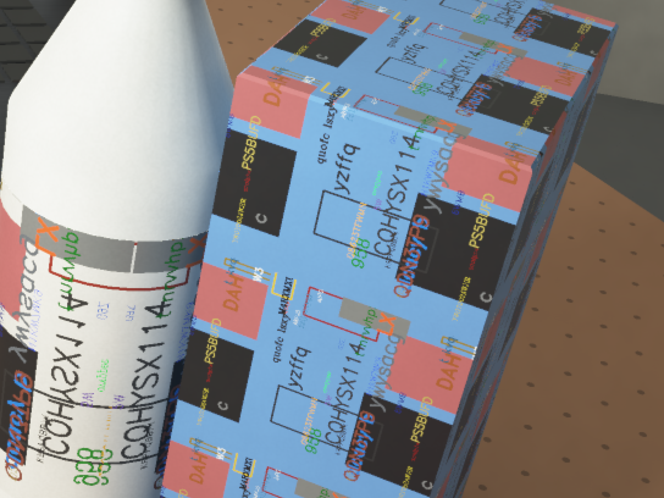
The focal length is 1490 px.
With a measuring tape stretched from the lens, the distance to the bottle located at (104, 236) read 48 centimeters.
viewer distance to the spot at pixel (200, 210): 49 centimeters
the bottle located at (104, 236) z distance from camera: 48 centimeters
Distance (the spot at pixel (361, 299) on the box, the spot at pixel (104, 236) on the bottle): 9 centimeters
